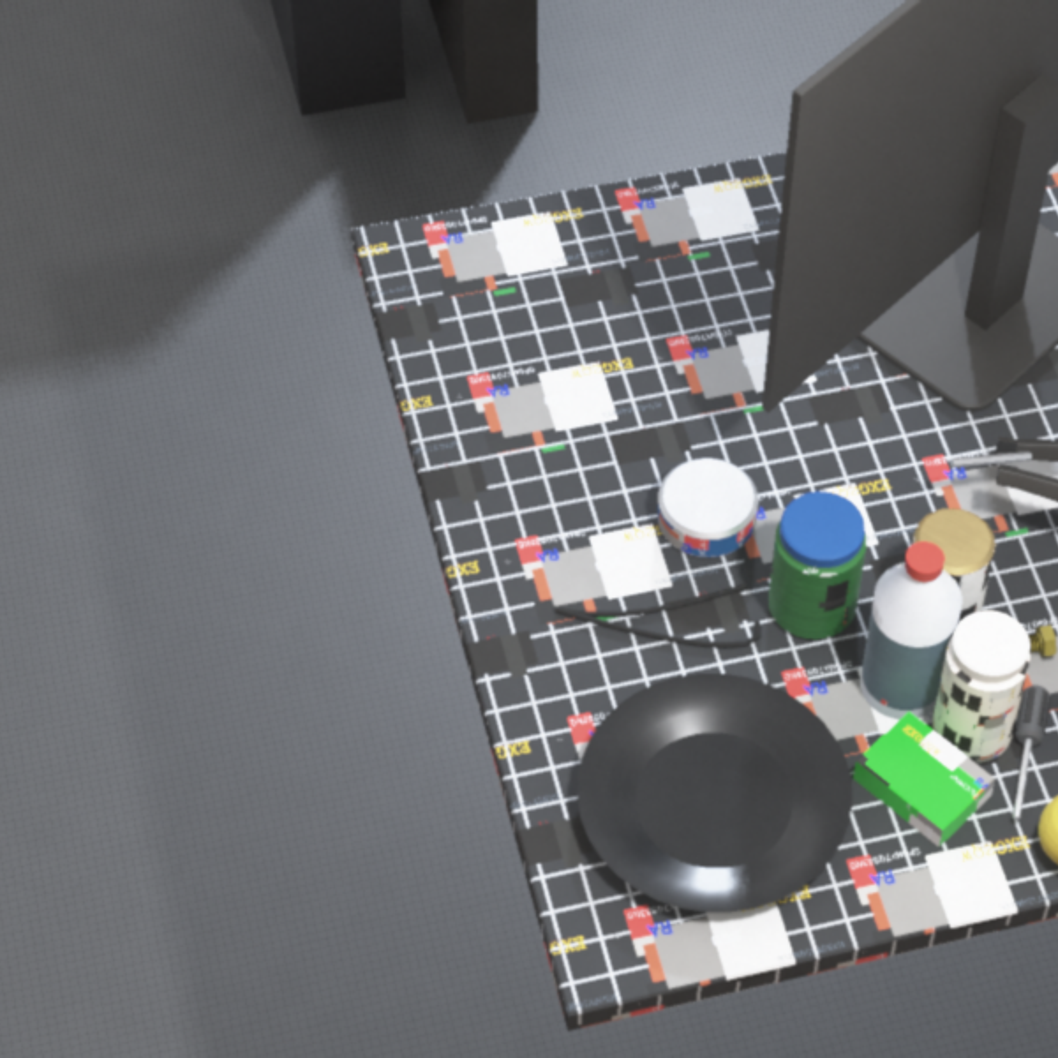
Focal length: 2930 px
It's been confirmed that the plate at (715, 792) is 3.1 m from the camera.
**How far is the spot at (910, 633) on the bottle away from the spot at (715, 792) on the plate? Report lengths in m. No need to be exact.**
0.3 m

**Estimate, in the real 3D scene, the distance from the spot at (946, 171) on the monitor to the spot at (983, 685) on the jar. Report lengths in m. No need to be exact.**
0.6 m

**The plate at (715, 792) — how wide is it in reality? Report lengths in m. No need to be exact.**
0.3 m

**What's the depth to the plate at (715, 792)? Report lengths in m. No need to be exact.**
3.1 m

